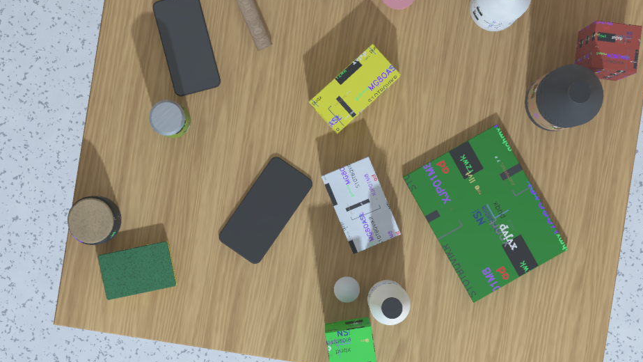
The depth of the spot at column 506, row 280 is 2.9 metres.
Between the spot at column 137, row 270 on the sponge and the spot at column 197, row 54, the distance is 0.3 metres.
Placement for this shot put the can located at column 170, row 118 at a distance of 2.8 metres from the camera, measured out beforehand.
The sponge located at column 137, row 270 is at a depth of 2.9 metres.
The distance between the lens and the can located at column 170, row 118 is 2.8 metres.
